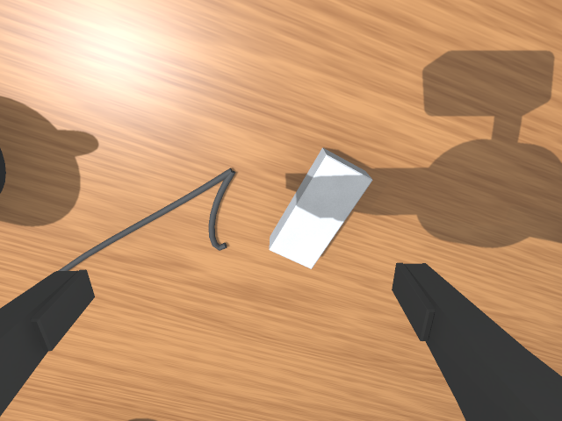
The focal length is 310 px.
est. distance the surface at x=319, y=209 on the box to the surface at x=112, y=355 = 249 mm.
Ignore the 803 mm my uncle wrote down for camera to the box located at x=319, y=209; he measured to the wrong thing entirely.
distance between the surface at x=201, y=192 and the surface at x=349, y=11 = 149 mm.
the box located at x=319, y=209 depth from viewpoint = 213 mm.
